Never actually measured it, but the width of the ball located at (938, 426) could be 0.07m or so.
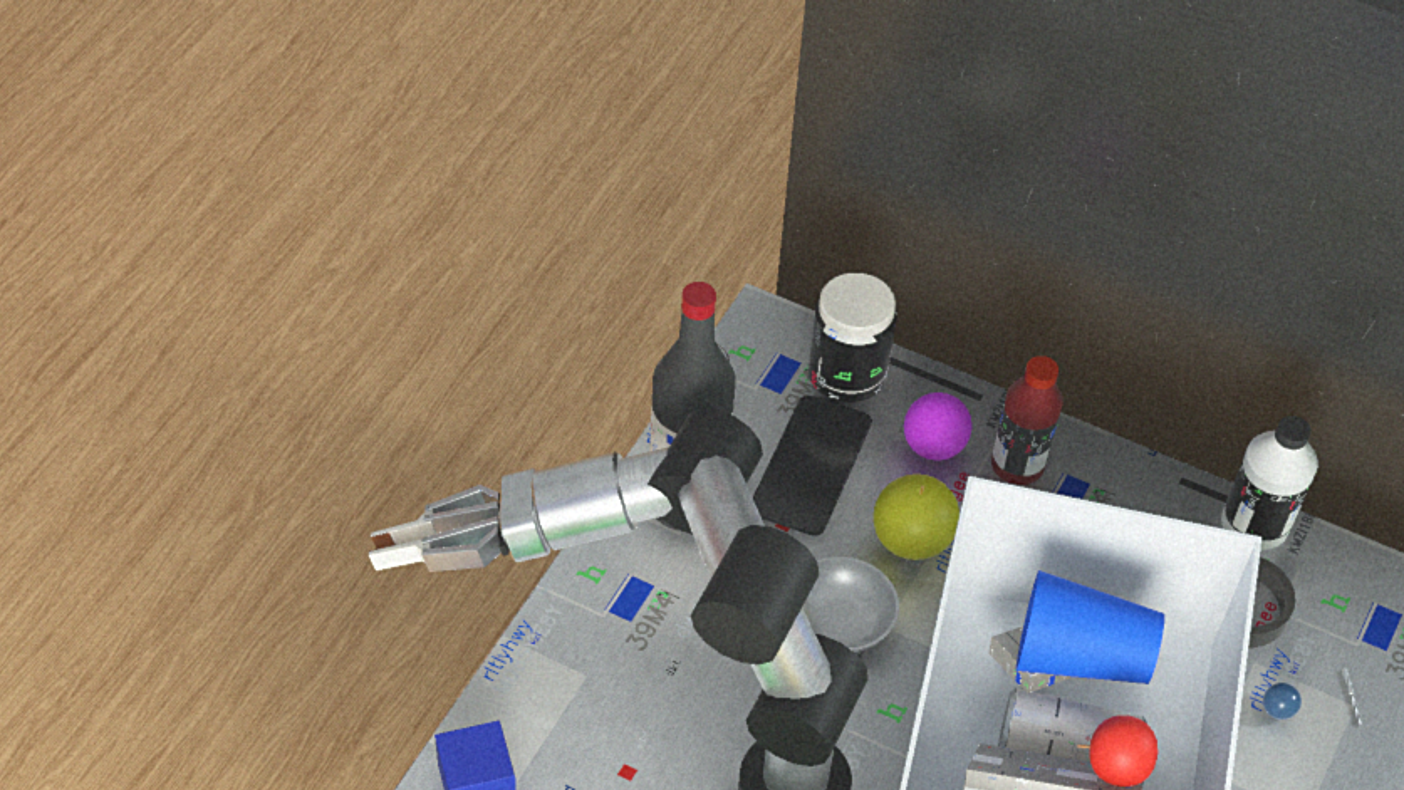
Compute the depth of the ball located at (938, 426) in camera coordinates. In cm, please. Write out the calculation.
Actual span: about 6.5 cm
Opposite edges: (904, 426), (972, 426)
Span in the image = 972 - 904 = 68 px
Focal length: about 2240 px
Depth = focal length * actual span / span in the image = 2240 * 6.5 / 68 = 214.1 cm
